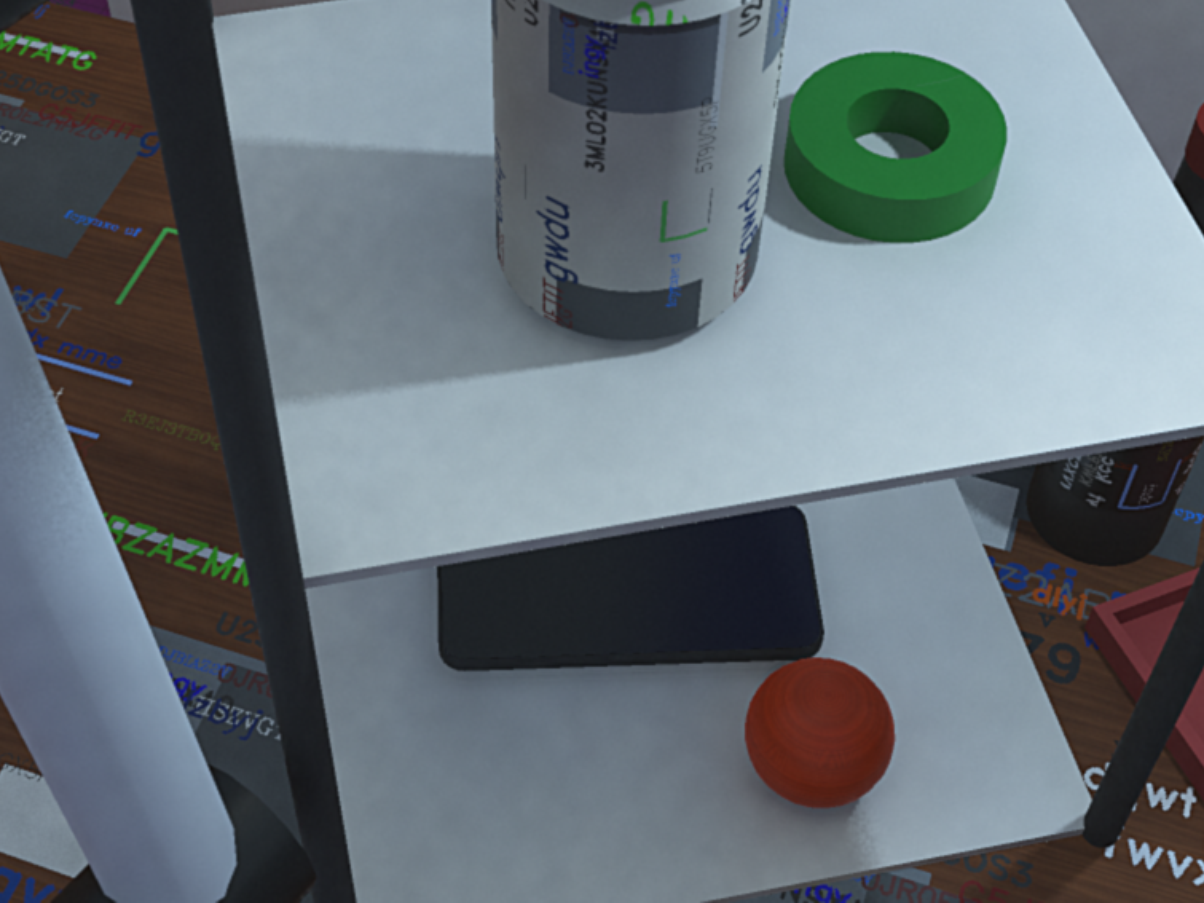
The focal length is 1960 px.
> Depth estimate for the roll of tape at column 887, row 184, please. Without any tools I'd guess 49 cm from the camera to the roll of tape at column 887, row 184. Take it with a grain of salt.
59.7 cm
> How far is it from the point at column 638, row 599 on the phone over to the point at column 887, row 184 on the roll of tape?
27.9 cm
